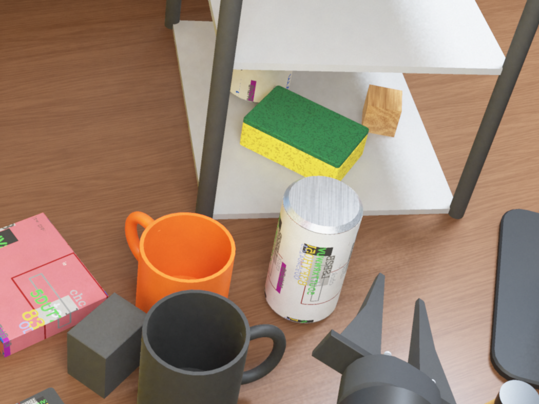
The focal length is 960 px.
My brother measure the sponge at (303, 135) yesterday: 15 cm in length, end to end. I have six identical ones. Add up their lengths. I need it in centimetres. Going by the figure you gave, it's 90 cm.
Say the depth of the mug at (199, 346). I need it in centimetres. The depth of the mug at (199, 346) is 97.9 cm.
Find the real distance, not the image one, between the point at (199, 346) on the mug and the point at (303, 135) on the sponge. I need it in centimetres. The straight-line distance between the point at (199, 346) on the mug and the point at (303, 135) on the sponge is 35.2 cm.
